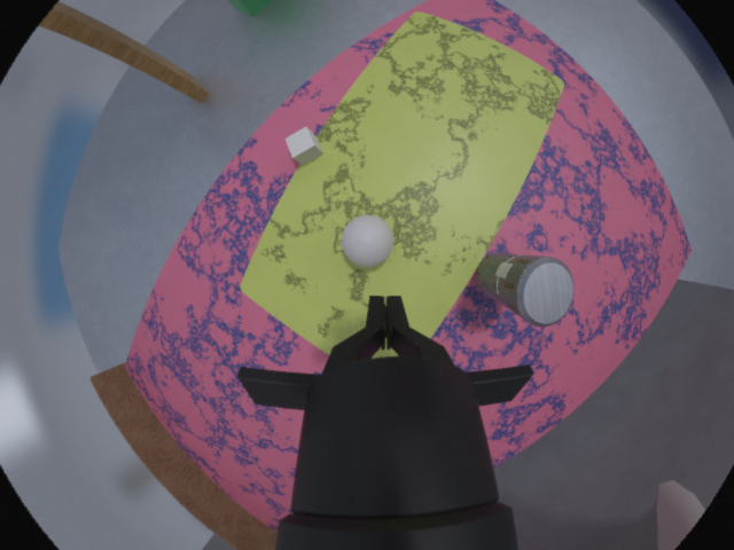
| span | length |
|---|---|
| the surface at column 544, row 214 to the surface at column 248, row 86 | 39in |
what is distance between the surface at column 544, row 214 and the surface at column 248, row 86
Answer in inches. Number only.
39

